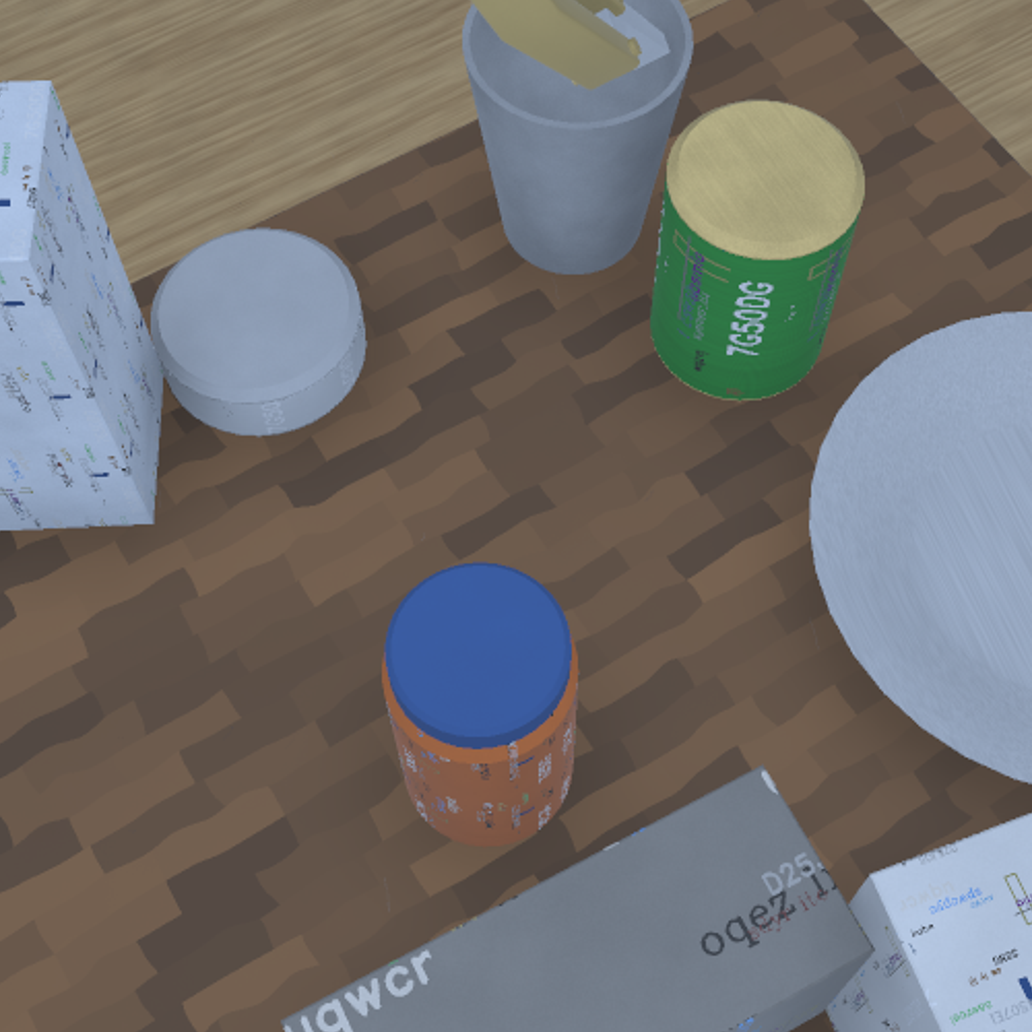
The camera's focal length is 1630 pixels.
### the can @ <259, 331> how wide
approx. 8.2 cm

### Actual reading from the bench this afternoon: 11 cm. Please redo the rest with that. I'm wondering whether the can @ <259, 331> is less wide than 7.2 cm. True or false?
false

